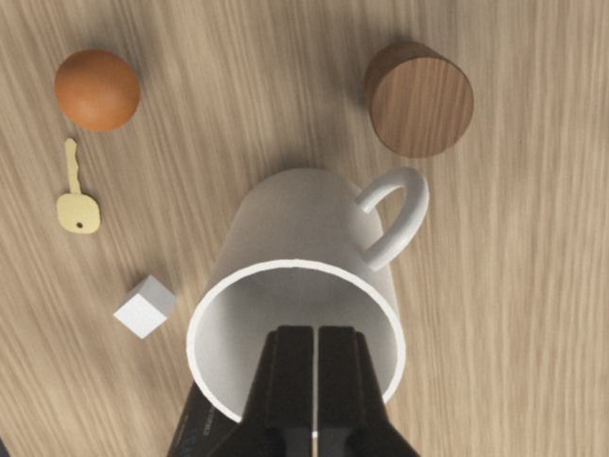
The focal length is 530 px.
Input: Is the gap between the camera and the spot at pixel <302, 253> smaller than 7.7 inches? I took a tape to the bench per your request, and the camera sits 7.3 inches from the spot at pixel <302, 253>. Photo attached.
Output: Yes
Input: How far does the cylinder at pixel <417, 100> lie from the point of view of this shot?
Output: Approx. 7.9 inches
